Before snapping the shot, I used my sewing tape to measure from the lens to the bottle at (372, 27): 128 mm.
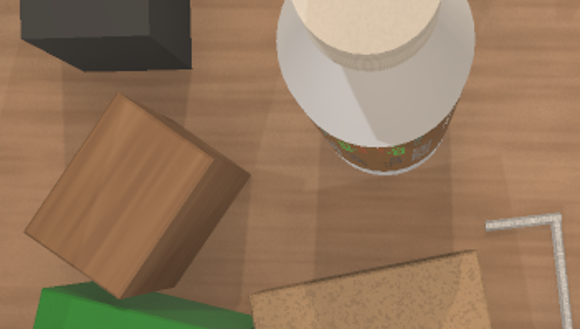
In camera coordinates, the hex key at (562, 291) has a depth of 236 mm.
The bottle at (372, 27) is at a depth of 128 mm.
